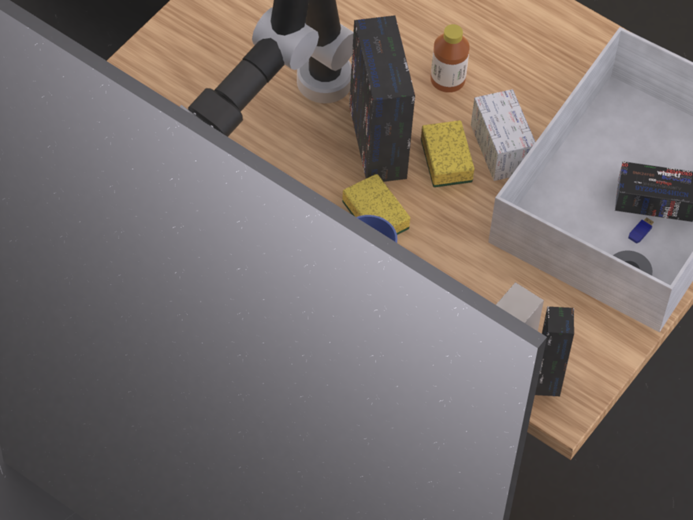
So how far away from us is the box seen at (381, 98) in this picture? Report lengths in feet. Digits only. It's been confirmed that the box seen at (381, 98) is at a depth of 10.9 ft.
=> 10.9
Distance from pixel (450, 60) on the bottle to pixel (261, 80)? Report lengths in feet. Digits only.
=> 1.2
